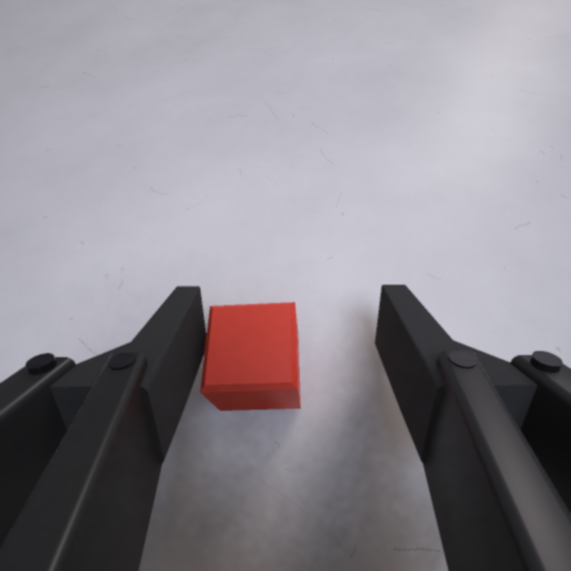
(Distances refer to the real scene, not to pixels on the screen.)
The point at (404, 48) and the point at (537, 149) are 10.6 centimetres apart.
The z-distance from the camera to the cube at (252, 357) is 9 centimetres.
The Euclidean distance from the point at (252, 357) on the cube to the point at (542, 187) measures 14.2 centimetres.
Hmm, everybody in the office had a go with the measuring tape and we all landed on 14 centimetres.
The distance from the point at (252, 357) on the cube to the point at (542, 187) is 14 centimetres.
